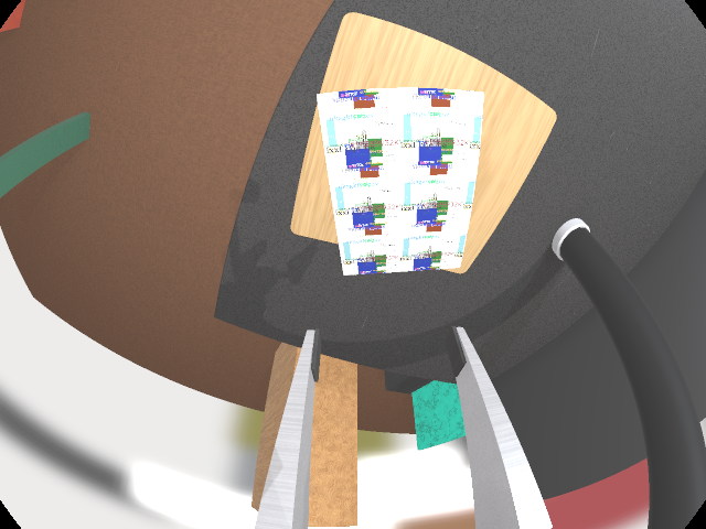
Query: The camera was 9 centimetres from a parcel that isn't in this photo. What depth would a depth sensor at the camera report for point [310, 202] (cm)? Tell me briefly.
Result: Close to 36.9 centimetres.
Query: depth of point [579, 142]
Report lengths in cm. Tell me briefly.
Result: Roughly 27.6 centimetres from the viewpoint.
